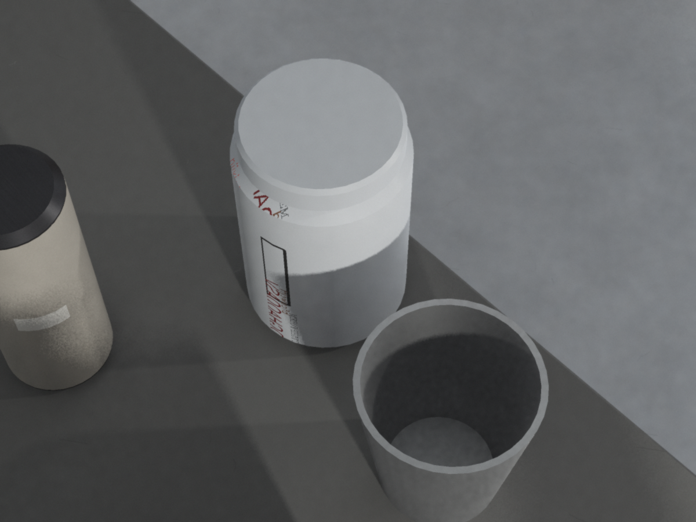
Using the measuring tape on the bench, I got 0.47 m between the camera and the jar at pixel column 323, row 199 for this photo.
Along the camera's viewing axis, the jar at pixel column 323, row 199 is 0.47 m out.
